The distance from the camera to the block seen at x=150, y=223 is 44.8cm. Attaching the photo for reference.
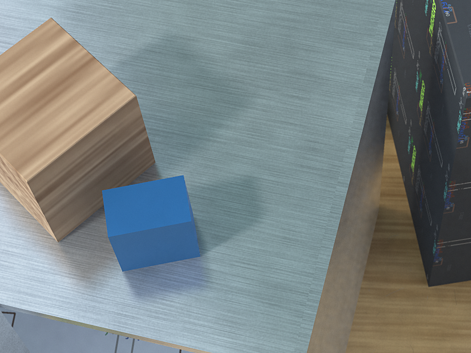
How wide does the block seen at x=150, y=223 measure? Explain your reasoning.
Distance ≈ 44.8 cm (from the question)
Opposite edges: (107, 231), (192, 215)
Span in the image = √((192 − 107)² + (231 − 215)²) = 86 px
Focal length ≈ 1090 px
Actual span = distance × span in the image ÷ focal length = 44.8 × 86 ÷ 1090 = 3.5 cm
